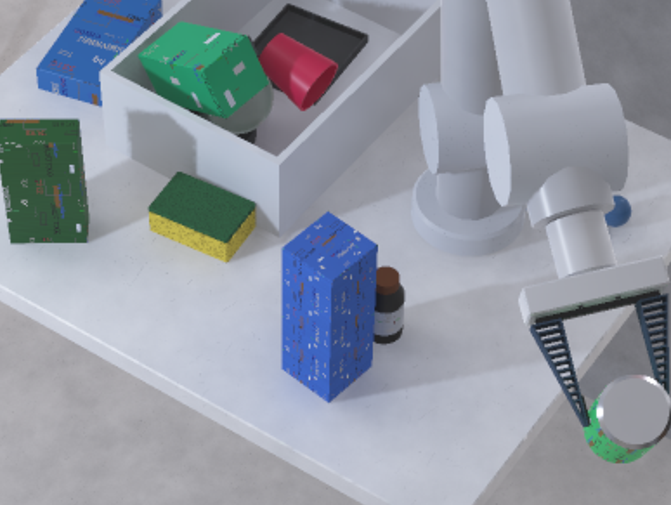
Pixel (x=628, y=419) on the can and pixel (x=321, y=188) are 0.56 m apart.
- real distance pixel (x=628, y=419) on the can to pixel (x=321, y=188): 0.56 m
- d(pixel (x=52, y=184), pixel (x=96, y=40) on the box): 0.24 m
